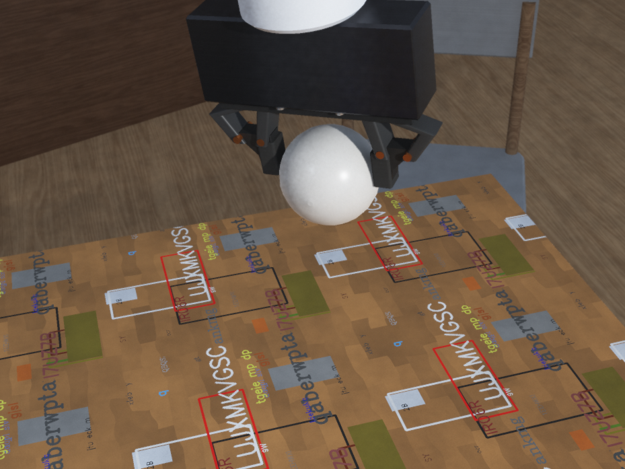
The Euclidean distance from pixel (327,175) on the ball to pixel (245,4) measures 10 centimeters.
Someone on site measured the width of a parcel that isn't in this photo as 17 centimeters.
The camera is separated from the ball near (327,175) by 50 centimeters.
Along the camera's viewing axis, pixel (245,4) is 45 centimeters out.
